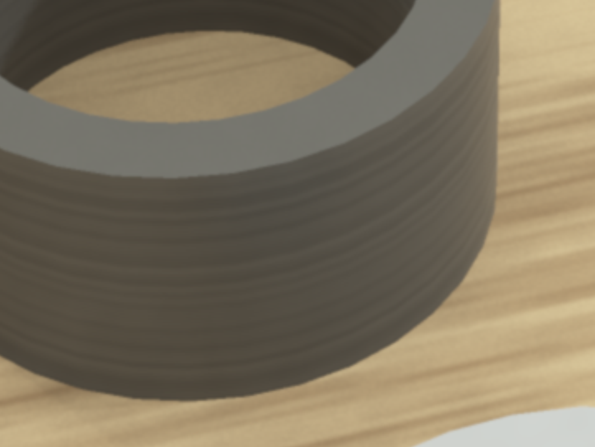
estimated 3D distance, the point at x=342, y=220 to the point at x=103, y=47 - 93 mm
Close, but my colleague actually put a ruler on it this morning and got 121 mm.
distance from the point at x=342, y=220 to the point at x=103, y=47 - 121 mm
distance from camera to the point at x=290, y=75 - 700 mm
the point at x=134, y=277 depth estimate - 606 mm
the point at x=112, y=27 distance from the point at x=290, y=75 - 42 mm
